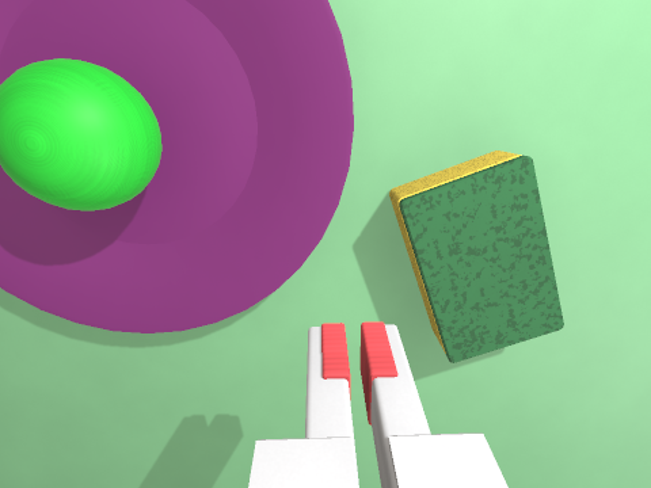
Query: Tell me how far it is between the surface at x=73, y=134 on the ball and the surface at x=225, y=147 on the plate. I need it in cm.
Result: 8 cm
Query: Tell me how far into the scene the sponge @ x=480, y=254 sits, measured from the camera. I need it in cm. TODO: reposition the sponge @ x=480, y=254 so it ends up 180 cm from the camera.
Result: 20 cm
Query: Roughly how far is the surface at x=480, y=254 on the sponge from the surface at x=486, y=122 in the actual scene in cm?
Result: 7 cm
